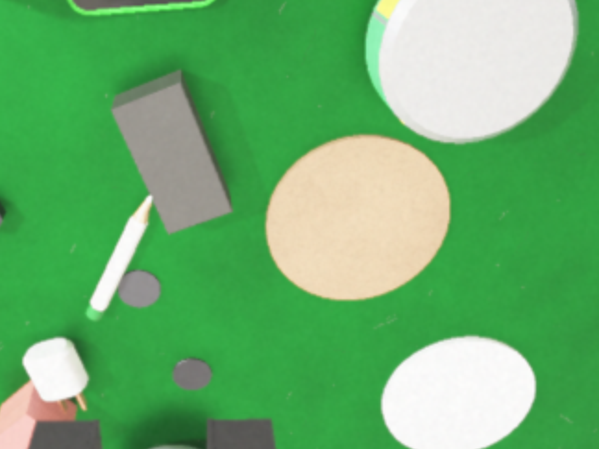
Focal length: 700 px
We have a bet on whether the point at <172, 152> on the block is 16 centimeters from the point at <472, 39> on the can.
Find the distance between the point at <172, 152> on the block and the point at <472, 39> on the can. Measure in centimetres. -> 14.1 centimeters
